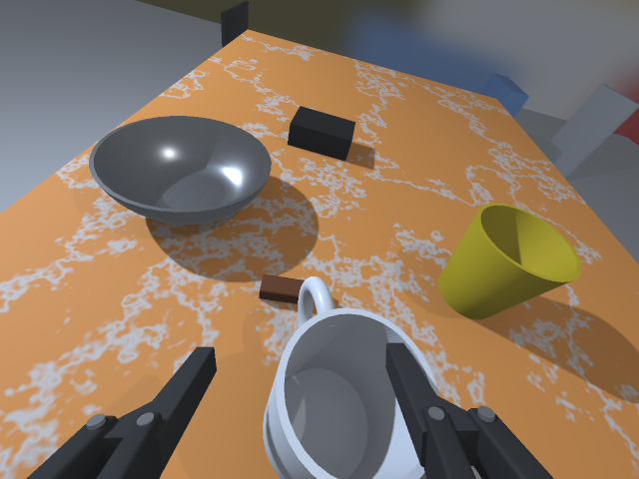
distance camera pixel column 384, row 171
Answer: Roughly 38 centimeters.
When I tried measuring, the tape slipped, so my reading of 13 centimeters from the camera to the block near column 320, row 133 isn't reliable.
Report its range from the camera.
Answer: Roughly 35 centimeters.
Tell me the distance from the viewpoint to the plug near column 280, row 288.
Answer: Roughly 21 centimeters.
